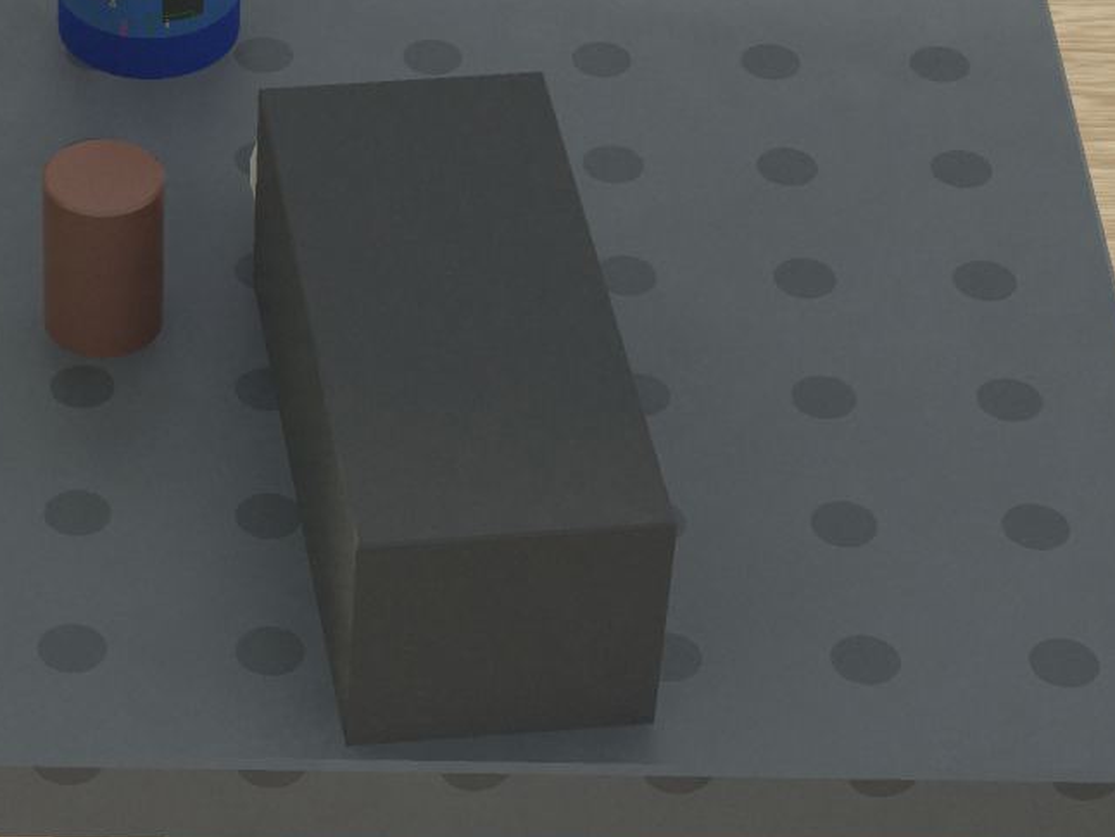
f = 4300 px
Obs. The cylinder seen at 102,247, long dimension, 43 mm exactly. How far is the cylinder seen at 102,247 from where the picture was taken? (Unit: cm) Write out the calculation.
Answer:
Actual span ≈ 4.3 cm (given)
Opposite edges: (102, 140), (102, 356)
Apparent span = 356 − 140 = 216 px
Distance = focal length × actual span ÷ apparent span = 4300 × 4.3 ÷ 216 = 85.6 cm
